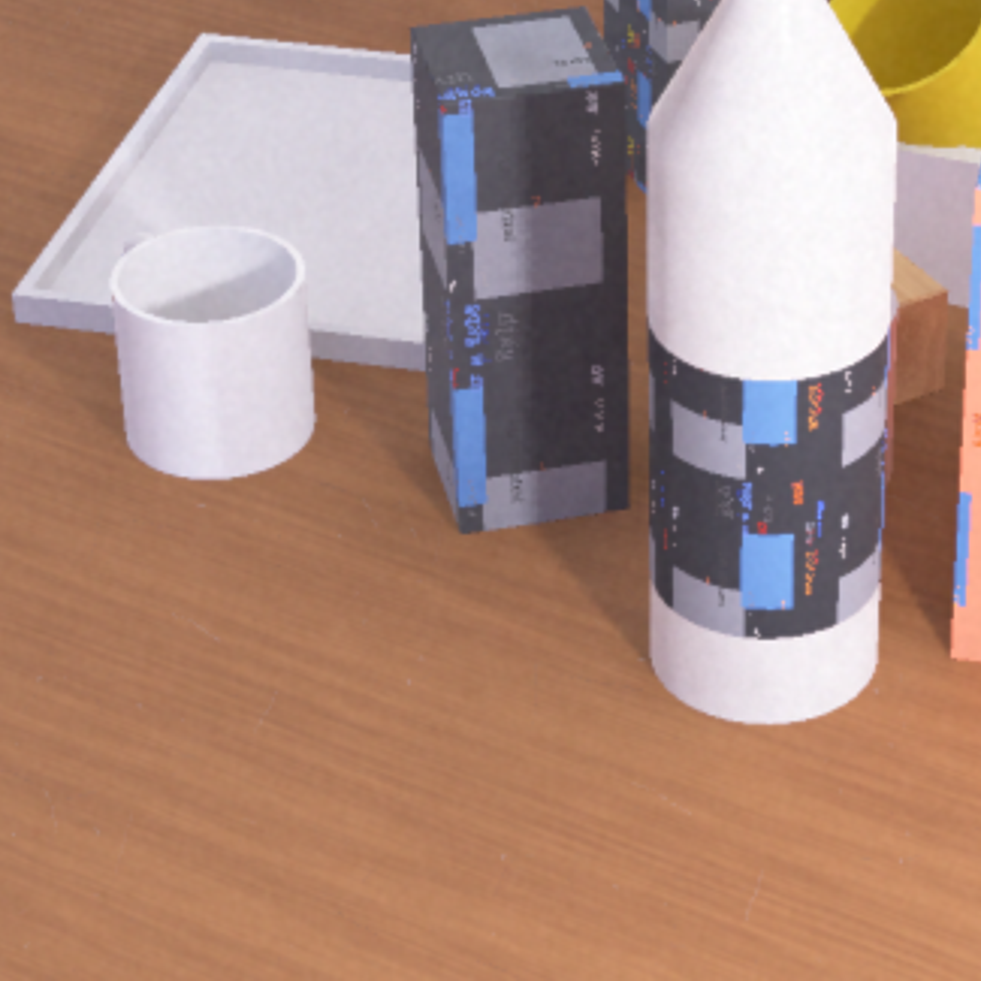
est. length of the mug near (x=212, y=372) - 11.1 centimetres.
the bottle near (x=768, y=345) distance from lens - 117.5 centimetres.
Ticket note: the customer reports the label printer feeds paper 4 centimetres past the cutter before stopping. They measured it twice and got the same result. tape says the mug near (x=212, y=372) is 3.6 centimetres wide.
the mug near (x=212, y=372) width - 3.6 centimetres.
